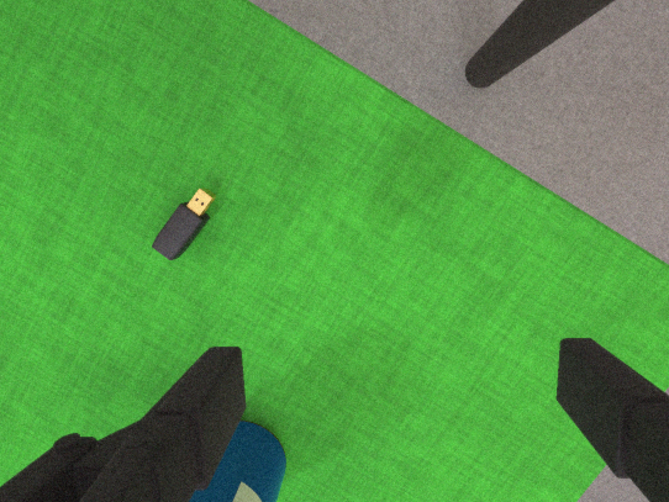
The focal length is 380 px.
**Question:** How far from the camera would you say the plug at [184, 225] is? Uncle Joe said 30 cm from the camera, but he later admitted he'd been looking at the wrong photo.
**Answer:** 20.1 cm.

